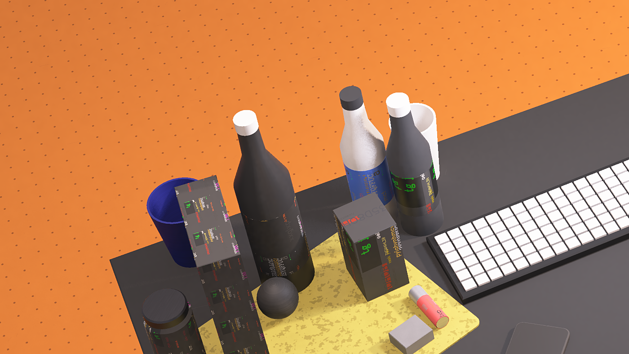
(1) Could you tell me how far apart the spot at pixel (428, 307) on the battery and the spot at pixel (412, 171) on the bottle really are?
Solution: Around 0.18 m, point to point.
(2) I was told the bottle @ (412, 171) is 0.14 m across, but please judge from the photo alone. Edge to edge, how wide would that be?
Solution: I'd estimate 0.06 m.
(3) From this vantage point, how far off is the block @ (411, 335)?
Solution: 2.99 m.
